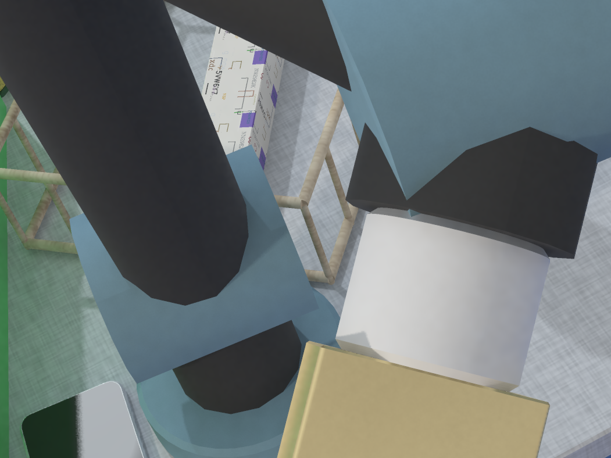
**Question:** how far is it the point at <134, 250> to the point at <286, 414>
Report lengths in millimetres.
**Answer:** The direct distance between the point at <134, 250> and the point at <286, 414> works out to 210 mm.

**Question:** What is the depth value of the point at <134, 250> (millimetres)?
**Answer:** The camera sees the point at <134, 250> at a depth of 920 mm.

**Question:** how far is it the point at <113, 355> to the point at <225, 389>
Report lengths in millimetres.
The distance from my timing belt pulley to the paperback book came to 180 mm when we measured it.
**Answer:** As the crow flies, the point at <113, 355> to the point at <225, 389> is 142 mm.

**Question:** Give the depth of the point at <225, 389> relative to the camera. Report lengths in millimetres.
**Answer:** The camera is separated from the point at <225, 389> by 1071 mm.

